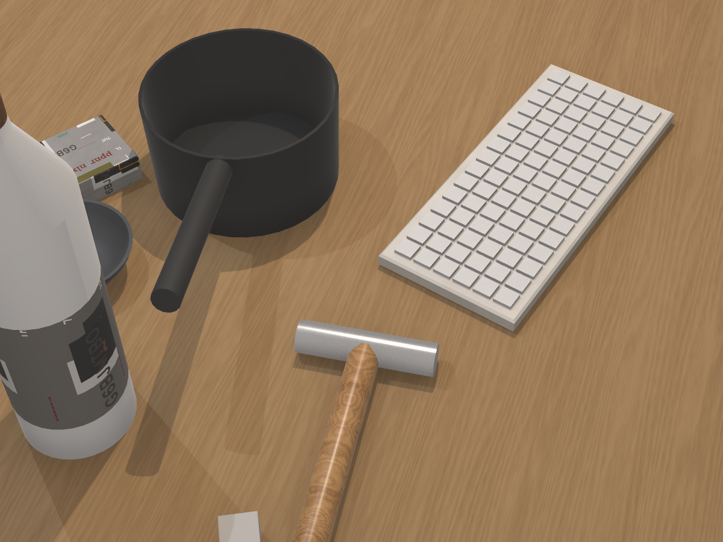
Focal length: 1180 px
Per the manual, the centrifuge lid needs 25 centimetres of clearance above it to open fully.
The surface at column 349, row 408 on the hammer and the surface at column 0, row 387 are 27.6 centimetres apart.
